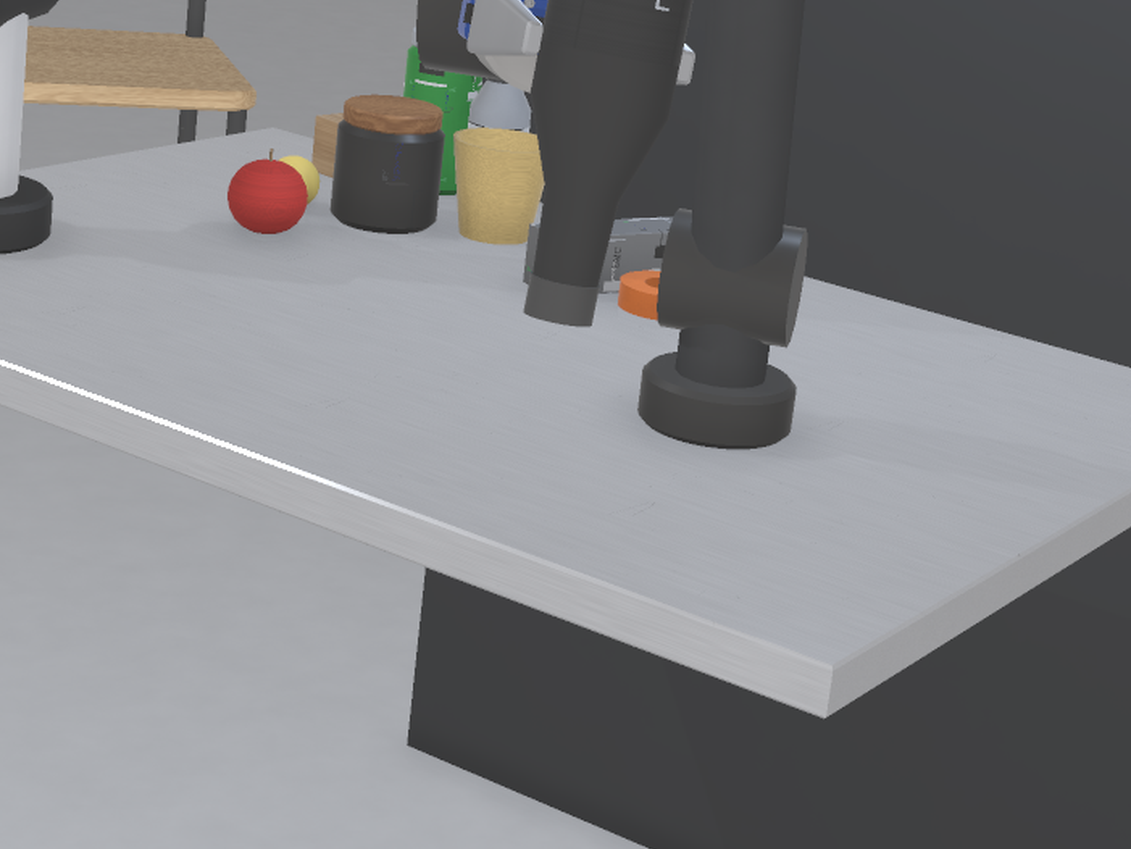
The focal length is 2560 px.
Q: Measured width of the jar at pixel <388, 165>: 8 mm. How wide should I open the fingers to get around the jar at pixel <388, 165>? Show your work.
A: 8 mm can't be right, so I'll go by the picture.
Depth ≈ 202.3 cm
Edges: (334, 159), (440, 169)
Apparent size = √((440 - 334)² + (169 - 159)²) = 106 px
Real size = depth × apparent size / focal length = 202.3 × 106 / 2560 = 8.4 cm
